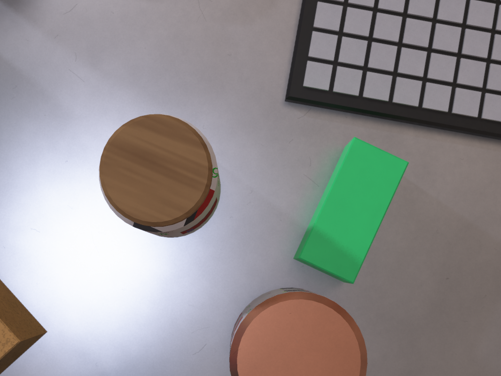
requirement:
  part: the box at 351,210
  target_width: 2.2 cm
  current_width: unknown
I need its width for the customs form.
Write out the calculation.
Distance: about 66.3 cm
Edge pixels: (322, 197), (380, 224)
Size in pixels = sqrt((380 - 322)^2 + (224 - 197)^2) = 64 px
Focal length: about 1140 px
Real size = distance * size in pixels / focal length = 66.3 * 64 / 1140 = 3.7 cm
